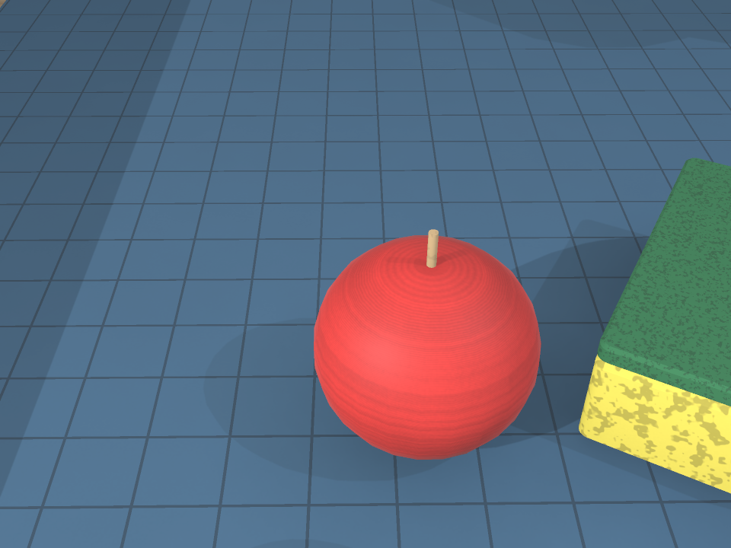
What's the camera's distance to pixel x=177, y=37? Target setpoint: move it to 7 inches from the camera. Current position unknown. 17.9 inches
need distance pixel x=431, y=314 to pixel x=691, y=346 2.8 inches
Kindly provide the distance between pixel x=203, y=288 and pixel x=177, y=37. 8.4 inches
